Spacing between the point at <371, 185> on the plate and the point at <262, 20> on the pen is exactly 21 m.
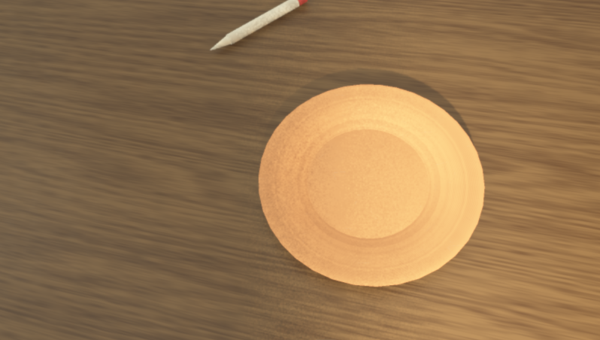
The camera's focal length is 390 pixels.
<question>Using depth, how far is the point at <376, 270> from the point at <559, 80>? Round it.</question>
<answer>about 24 cm</answer>
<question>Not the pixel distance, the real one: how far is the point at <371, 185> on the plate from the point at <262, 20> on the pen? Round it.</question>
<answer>About 21 cm, going by the photo. Is 21 m a typo?</answer>
